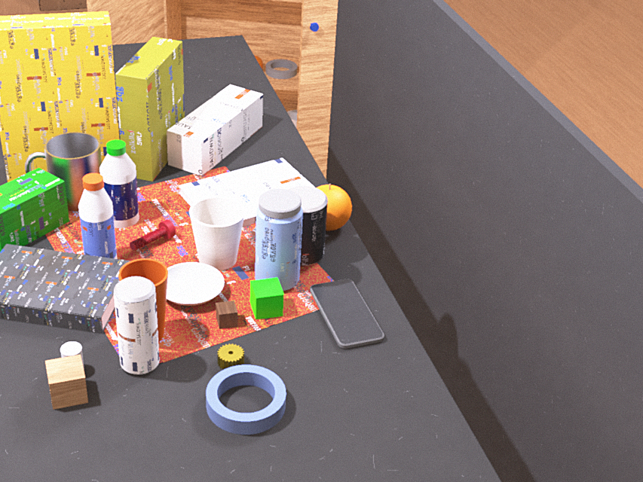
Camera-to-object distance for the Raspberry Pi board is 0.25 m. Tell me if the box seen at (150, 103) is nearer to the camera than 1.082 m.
no
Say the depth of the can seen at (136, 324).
1.243 m.
